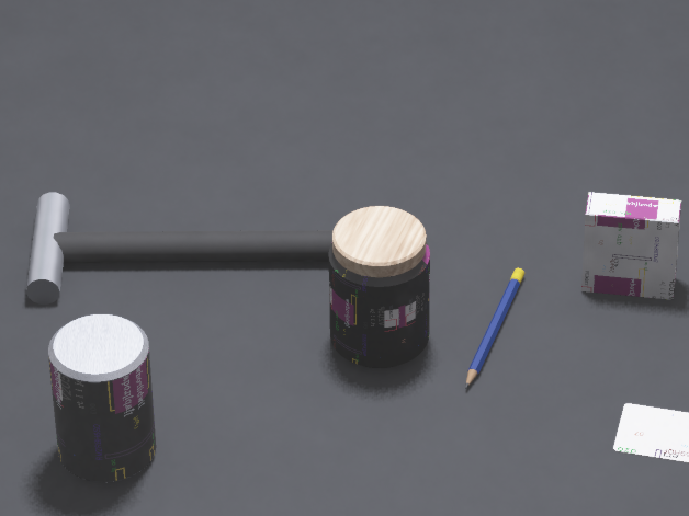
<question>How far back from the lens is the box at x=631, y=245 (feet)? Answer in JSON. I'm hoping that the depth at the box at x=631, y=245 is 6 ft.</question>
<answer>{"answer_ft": 8}</answer>
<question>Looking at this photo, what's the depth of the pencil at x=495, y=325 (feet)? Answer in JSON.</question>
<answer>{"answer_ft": 8}</answer>
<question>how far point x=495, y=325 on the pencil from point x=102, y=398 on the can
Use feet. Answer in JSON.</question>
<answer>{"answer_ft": 1}</answer>
